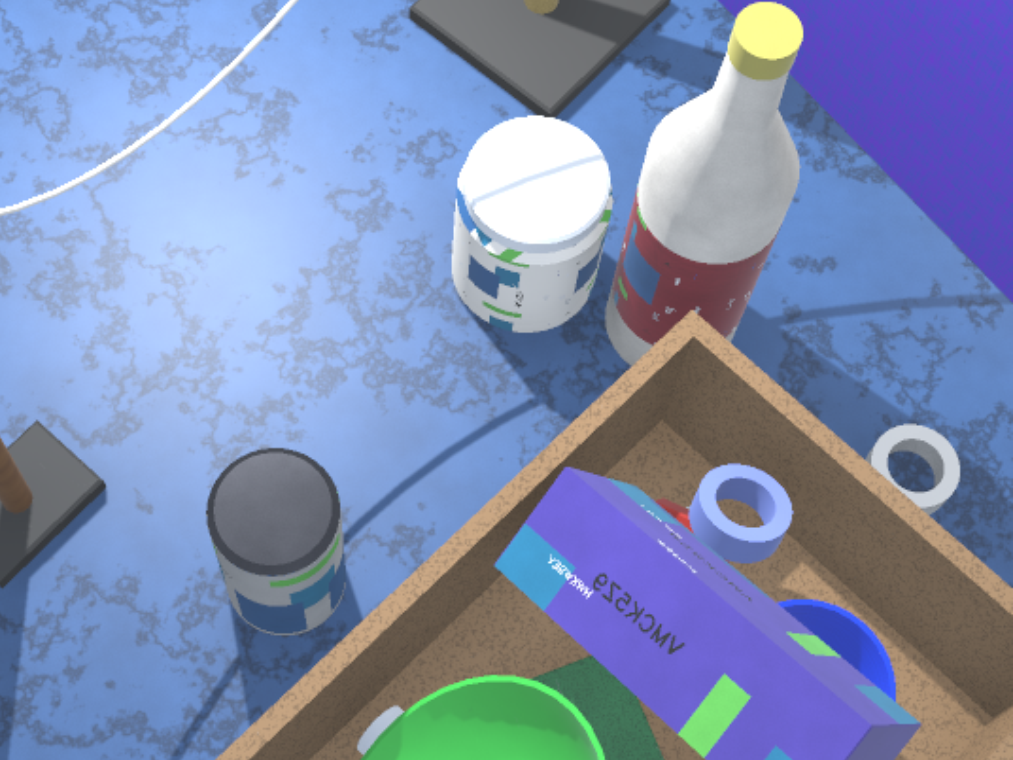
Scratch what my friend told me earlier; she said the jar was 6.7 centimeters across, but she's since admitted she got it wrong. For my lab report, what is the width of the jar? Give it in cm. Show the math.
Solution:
Depth ~ 95.0 cm
Opposite edges: (454, 219), (605, 229)
Size in the image = sqrt((605 - 454)**2 + (229 - 219)**2) = 151 px
Focal length ~ 1740 px
Real size = depth * size in the image / focal length = 95.0 * 151 / 1740 = 8.2 cm
